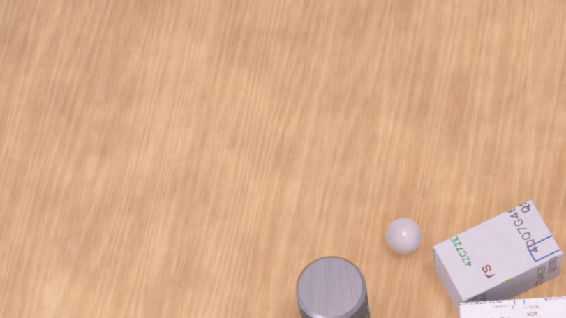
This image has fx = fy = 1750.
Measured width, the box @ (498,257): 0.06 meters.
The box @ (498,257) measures 0.06 meters across.
